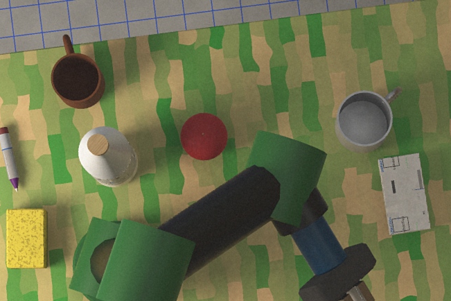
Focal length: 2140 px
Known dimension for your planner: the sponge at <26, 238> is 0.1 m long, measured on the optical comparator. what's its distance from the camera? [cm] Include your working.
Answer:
True span = 10.0 cm, as given
Edge pixels: (27, 209), (27, 268)
Apparent span = 268 − 209 = 59 px
Distance from the camera = focal length × true span ÷ apparent span = 2140 × 10.0 ÷ 59 = 362.7 cm
